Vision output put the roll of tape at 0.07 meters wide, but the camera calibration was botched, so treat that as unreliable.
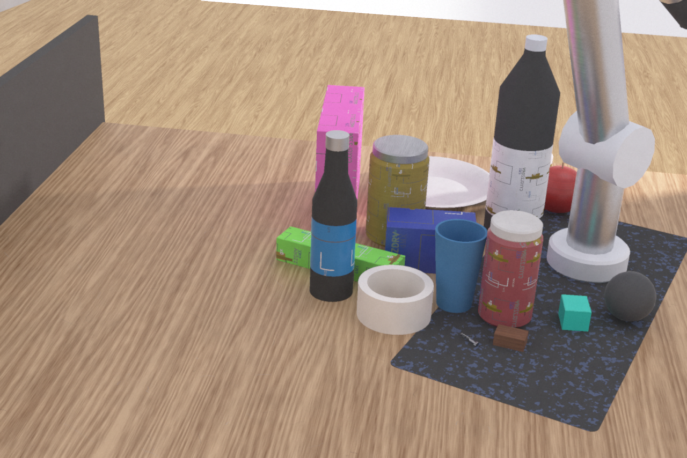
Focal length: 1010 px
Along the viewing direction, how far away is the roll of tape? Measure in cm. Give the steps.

Real size ≈ 9.6 cm
Opposite edges: (357, 297), (431, 301)
Size in pixels = √((431 - 357)² + (301 - 297)²) = 74 px
Depth = focal length × real size / size in pixels = 1010 × 9.6 / 74 = 131.0 cm
